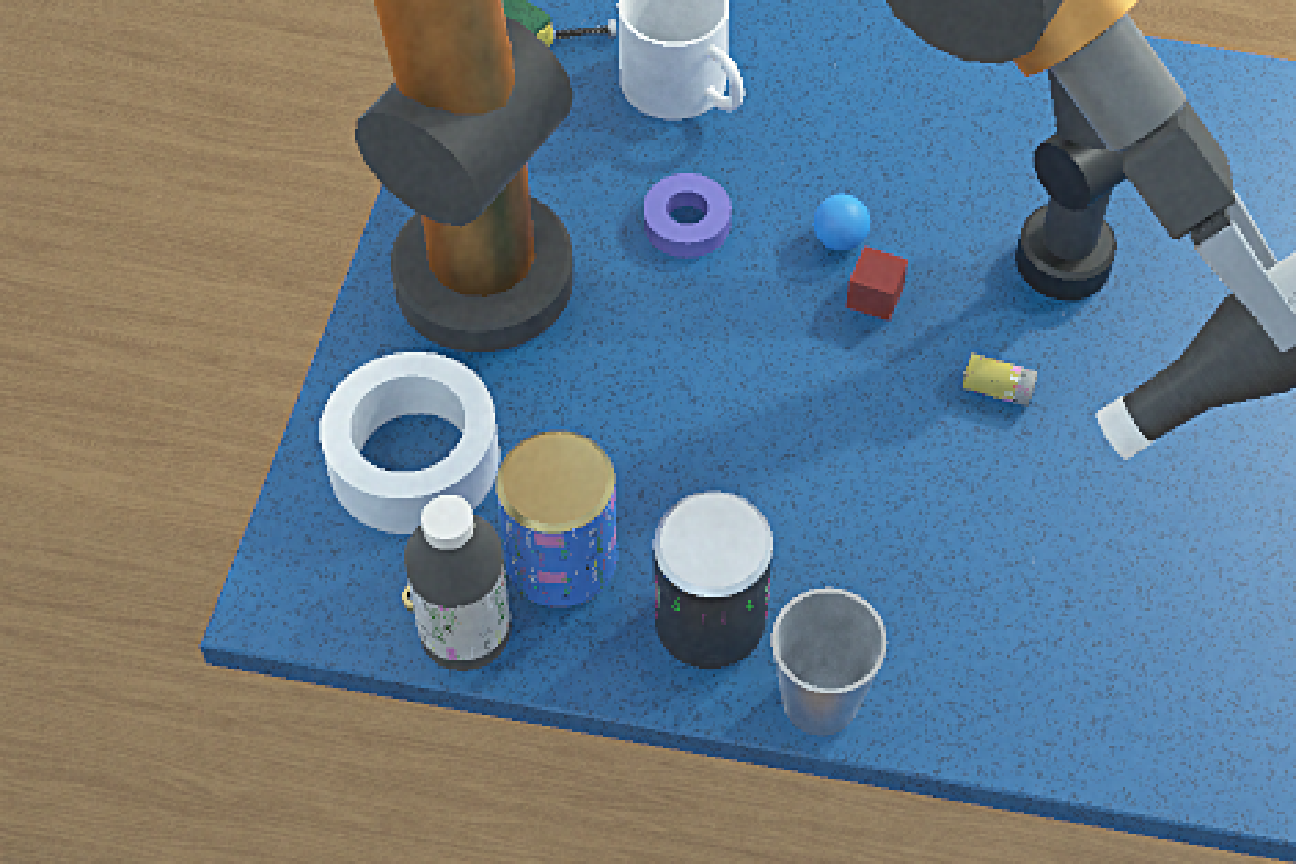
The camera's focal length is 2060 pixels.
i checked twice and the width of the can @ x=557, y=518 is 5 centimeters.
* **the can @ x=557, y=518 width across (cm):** 5
